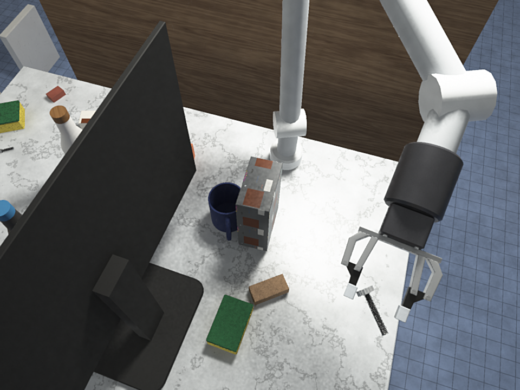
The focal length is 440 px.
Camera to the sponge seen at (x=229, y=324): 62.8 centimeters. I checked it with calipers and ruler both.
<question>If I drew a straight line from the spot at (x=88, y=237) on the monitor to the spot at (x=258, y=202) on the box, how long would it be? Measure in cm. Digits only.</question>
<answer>24.8</answer>
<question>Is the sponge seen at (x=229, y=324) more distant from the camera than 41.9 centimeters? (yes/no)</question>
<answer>Yes</answer>
